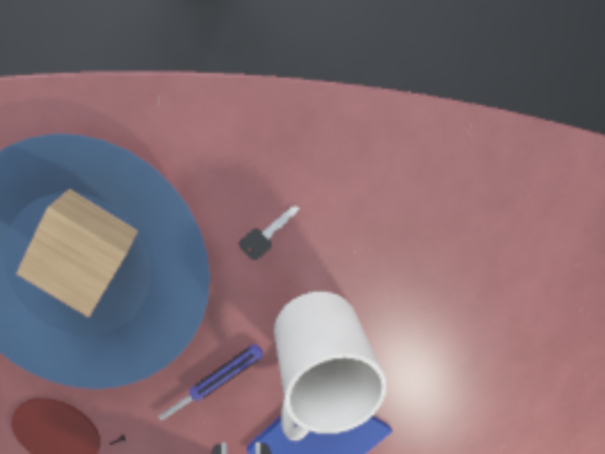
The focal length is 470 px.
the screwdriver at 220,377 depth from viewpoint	37.8 cm
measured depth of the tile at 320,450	43.1 cm
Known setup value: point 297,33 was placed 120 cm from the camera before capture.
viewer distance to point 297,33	120 cm
